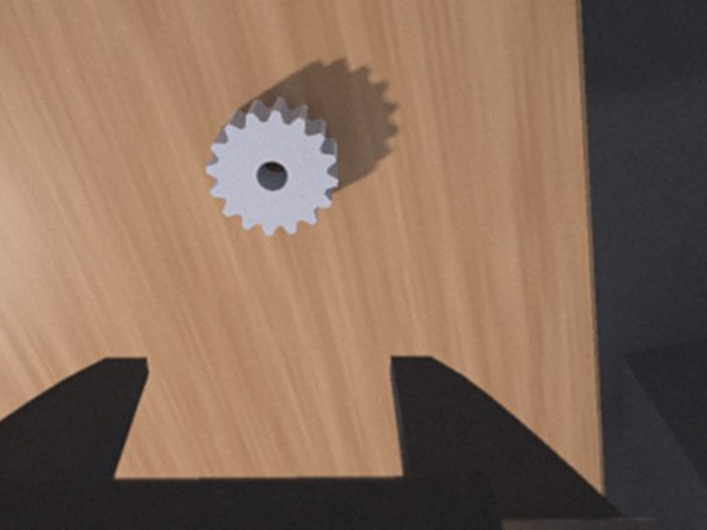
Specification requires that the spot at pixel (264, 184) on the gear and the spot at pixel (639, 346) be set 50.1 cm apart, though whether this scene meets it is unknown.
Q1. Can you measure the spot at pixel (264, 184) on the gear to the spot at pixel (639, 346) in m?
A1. ~1.185 m

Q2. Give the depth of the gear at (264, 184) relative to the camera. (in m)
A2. ~0.183 m

